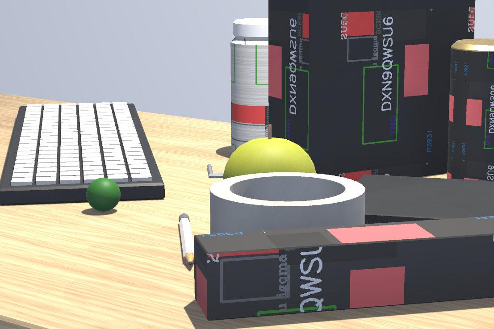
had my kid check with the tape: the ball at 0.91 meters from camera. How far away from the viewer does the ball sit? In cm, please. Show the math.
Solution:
Distance from the camera ≈ 91.0 cm (your figure)
There's nothing to calculate: the depth is 91.0 cm.
